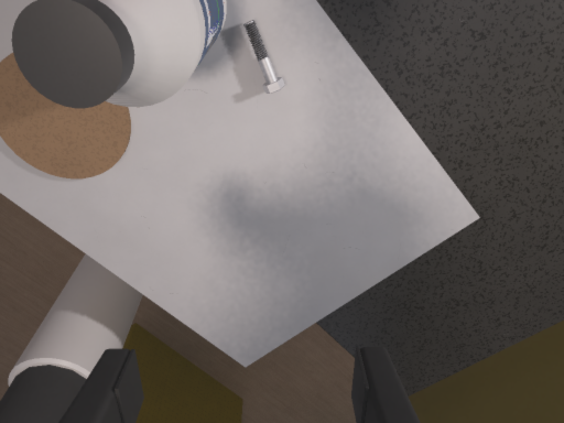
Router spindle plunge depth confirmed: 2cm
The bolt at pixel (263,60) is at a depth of 27.3cm.
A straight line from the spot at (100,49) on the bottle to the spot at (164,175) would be 20.8cm long.
